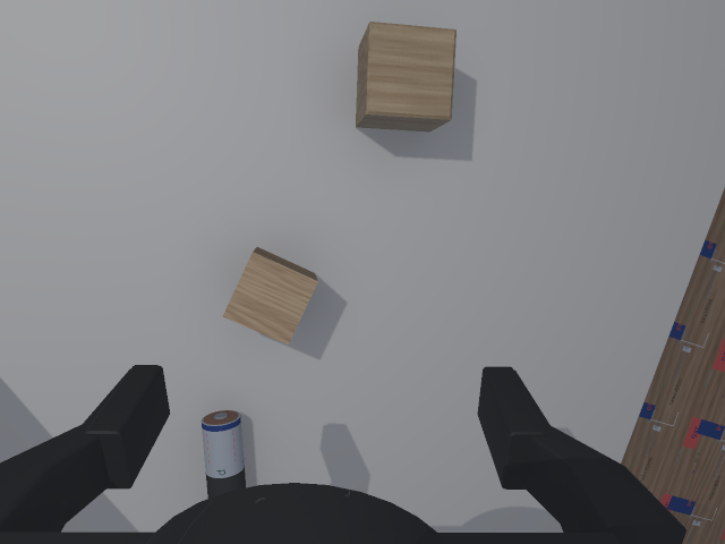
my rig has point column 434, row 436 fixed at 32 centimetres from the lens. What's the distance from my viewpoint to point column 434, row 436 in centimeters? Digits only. 32
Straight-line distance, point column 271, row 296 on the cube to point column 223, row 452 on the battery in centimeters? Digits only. 9.4
